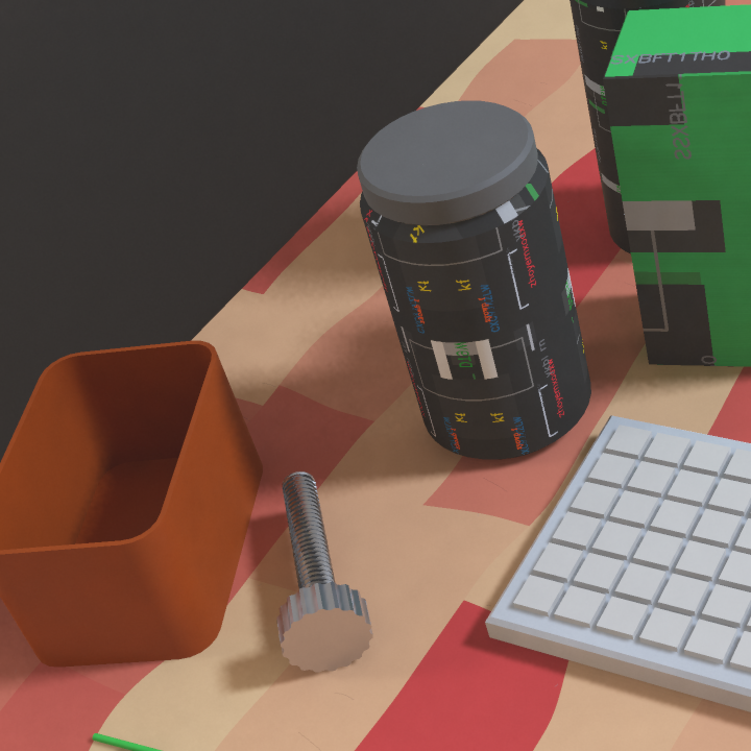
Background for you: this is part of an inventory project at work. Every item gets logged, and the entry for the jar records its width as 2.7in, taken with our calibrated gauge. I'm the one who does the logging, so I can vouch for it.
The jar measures 2.7in across.
